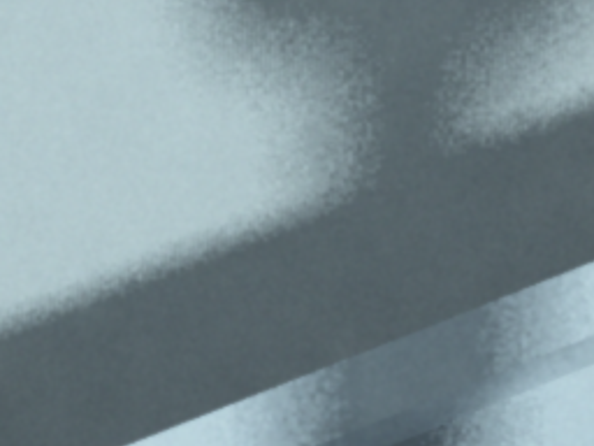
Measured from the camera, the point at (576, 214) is 0.124 meters away.
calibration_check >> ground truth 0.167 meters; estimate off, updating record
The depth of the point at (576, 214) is 0.167 meters.
